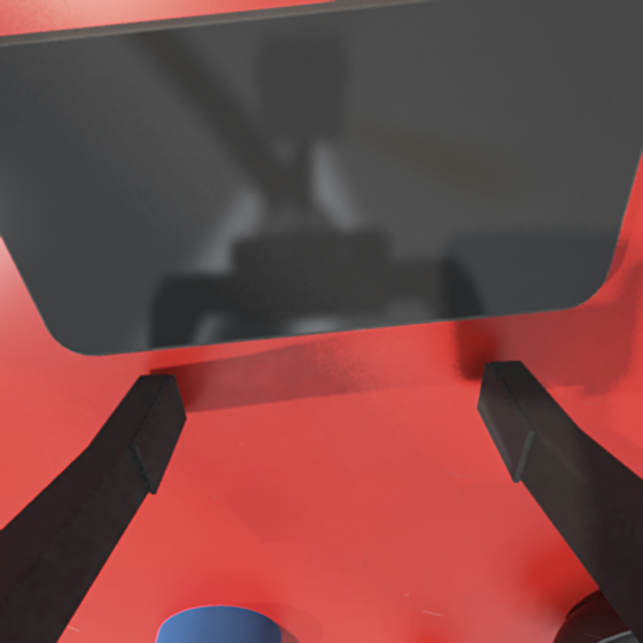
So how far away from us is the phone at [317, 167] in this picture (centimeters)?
It's about 8.9 centimeters away.
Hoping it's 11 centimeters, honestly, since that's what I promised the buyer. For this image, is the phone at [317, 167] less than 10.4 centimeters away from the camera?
yes
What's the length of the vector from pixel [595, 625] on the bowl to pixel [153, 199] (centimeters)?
About 25 centimeters, straight-line.
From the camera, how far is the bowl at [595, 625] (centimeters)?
Close to 17.9 centimeters.
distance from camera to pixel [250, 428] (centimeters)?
The camera is 13.7 centimeters from pixel [250, 428].
